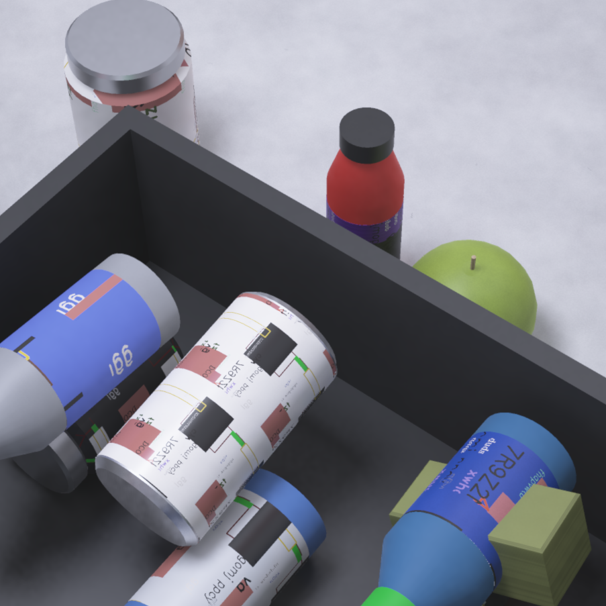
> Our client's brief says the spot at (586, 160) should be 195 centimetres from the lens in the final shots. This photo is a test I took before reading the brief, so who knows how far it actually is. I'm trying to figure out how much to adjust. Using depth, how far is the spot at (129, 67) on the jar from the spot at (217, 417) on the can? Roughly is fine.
About 25 centimetres, straight-line.
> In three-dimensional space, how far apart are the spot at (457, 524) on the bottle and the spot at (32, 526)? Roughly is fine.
Roughly 25 centimetres.
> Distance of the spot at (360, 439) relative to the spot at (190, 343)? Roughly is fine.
12 centimetres
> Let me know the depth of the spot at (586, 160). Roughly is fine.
99 centimetres or so.
